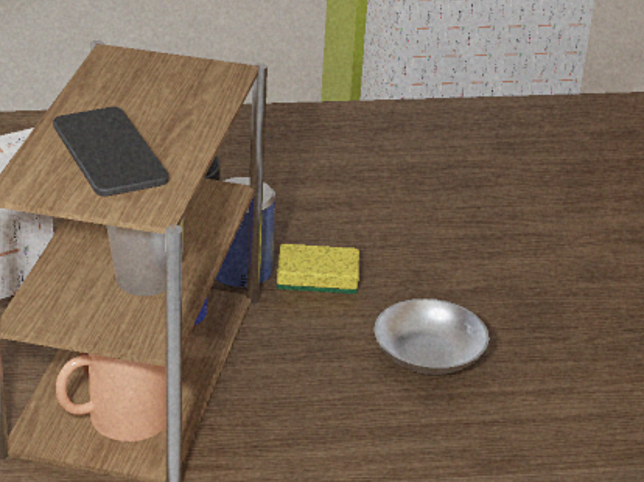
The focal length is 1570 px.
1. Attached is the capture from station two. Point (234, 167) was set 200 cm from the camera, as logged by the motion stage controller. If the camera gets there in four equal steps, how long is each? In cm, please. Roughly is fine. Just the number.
50
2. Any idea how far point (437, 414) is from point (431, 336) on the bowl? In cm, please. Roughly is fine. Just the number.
13
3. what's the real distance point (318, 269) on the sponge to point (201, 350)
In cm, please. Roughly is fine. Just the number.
18
